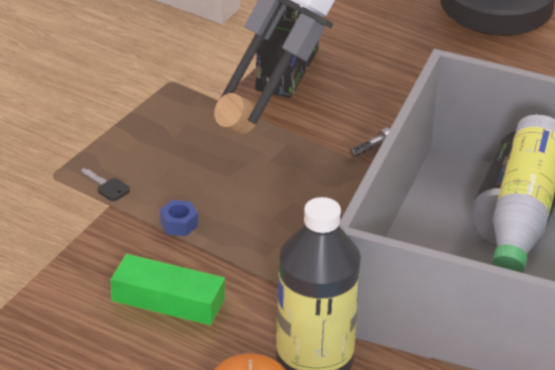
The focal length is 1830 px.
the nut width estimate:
0.04 m
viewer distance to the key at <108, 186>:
1.81 m
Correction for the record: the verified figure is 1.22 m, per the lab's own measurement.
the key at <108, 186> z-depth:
1.22 m
